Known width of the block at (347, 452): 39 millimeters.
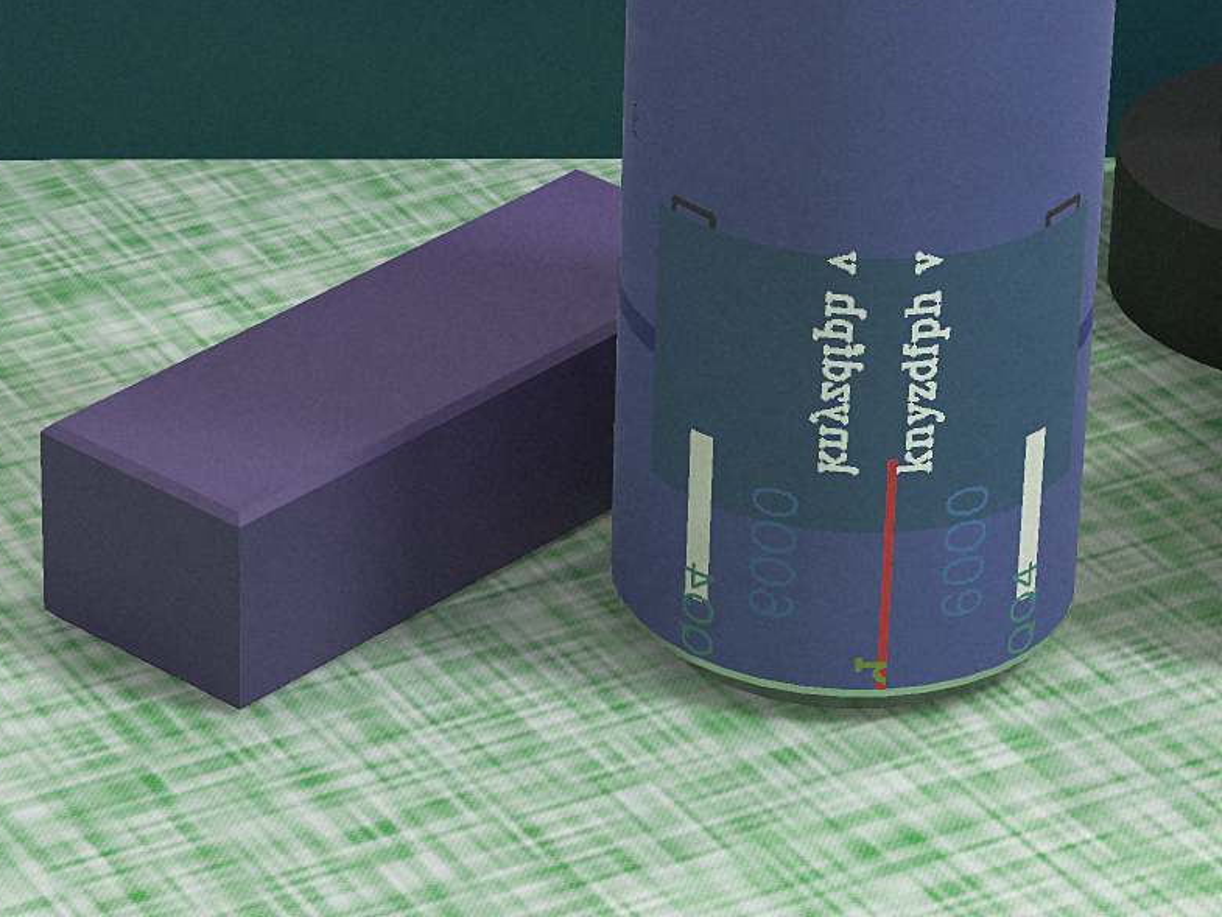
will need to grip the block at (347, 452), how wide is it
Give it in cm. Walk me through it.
True span = 3.9 cm (as stated)
Answer: 3.9 cm
